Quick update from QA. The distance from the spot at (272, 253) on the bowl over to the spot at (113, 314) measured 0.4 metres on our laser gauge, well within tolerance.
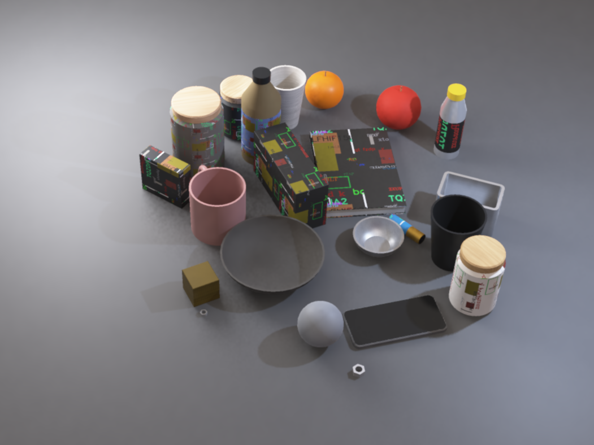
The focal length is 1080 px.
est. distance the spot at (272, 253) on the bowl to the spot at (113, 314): 0.4 metres
